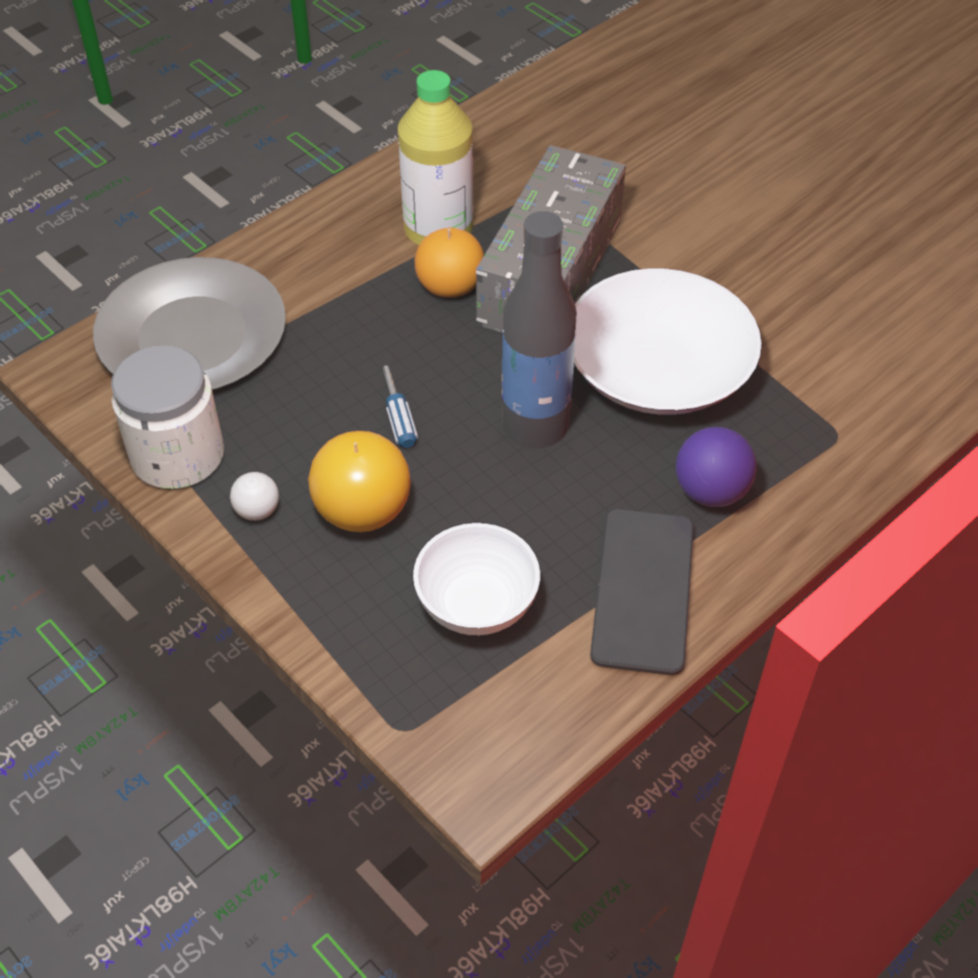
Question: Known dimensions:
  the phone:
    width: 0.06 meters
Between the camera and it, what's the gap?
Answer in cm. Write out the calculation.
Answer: Real size ≈ 6.0 cm, as given
Opposite edges: (597, 586), (688, 597)
Size in the image = √((688 − 597)² + (597 − 586)²) = 92 px
Focal length ≈ 1430 px
Distance from the camera = focal length × real size / size in the image = 1430 × 6.0 / 92 = 93.3 cm
